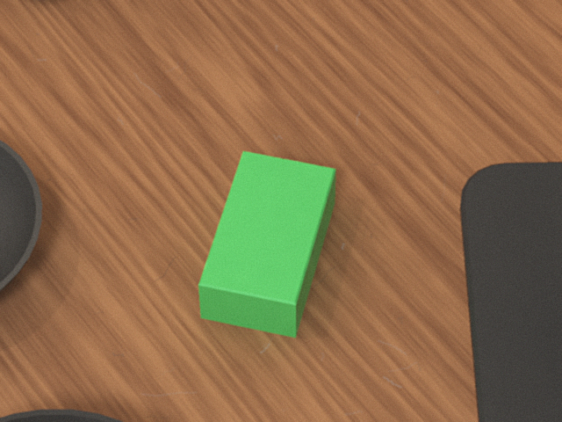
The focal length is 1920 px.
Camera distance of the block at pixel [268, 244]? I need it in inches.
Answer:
37.1
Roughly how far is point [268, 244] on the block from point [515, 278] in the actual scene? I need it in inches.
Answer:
4.9
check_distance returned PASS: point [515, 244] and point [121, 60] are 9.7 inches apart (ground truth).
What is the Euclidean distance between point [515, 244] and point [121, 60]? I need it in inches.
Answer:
9.7
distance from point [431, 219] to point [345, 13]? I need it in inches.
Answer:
5.9
